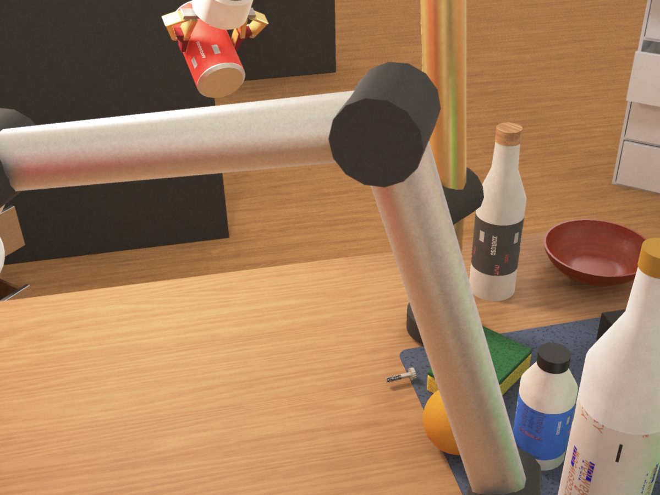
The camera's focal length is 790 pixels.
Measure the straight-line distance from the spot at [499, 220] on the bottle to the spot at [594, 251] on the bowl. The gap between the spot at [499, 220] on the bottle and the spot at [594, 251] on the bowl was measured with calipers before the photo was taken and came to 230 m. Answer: 230 m can't be right. It looks like about 226 millimeters.
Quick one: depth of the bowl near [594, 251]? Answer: roughly 1112 millimeters
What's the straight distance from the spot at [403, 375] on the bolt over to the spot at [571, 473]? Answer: roughly 247 millimeters
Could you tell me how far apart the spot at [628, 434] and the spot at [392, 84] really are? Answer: roughly 358 millimeters
